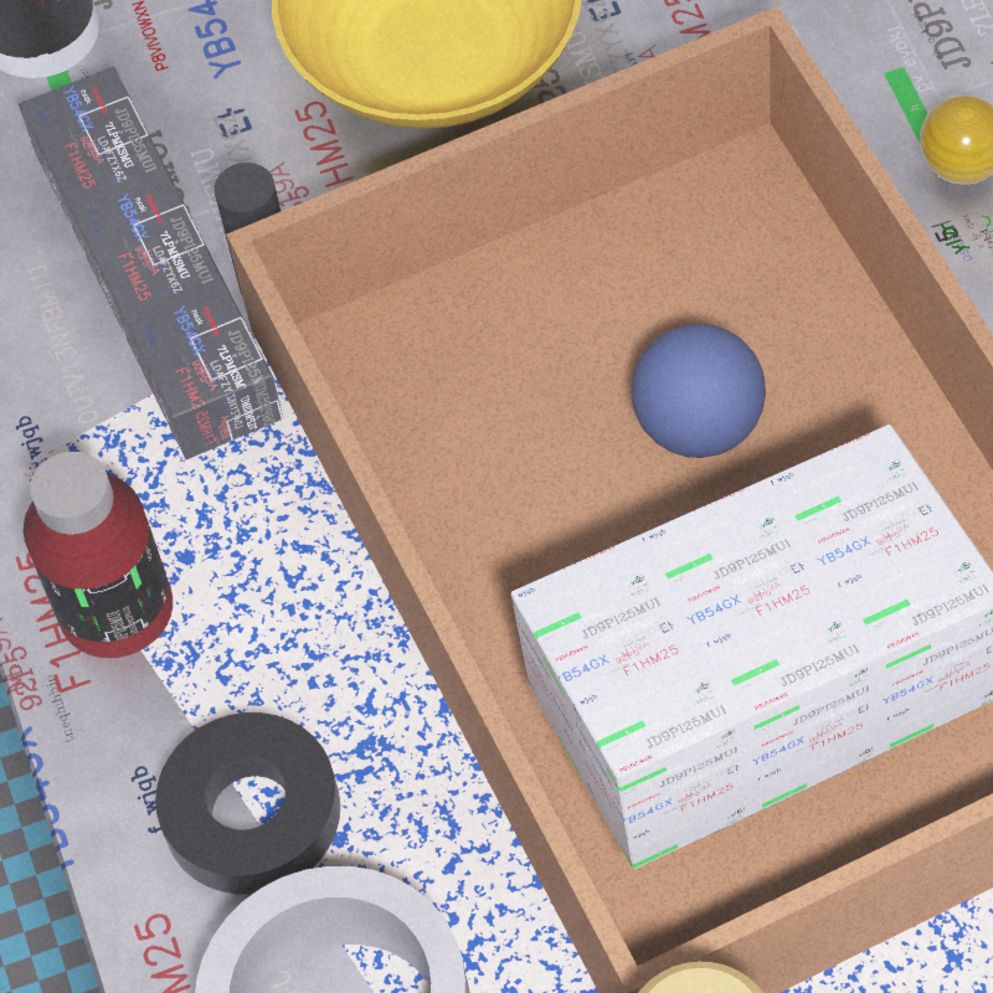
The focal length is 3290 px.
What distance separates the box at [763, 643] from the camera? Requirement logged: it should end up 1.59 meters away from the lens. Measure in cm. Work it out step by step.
Physical size: about 17.4 cm
Edge pixels: (559, 737), (972, 542)
Size in the image = sqrt((972 - 559)^2 + (737 - 542)^2) = 457 px
Distance from the camera = focal length * physical size / size in the image = 3290 * 17.4 / 457 = 125.3 cm
